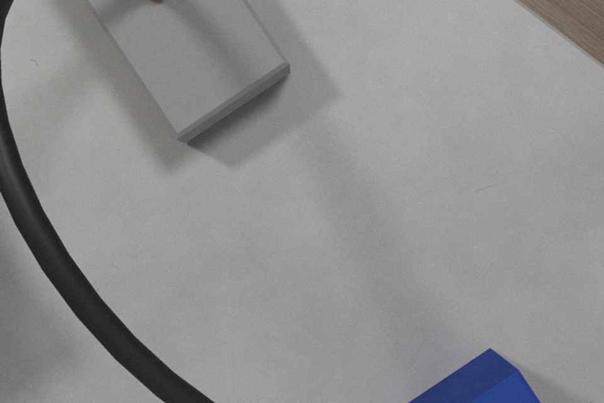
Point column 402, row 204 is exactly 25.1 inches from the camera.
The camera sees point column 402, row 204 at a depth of 25.1 inches.
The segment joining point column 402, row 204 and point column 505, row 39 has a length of 4.2 inches.
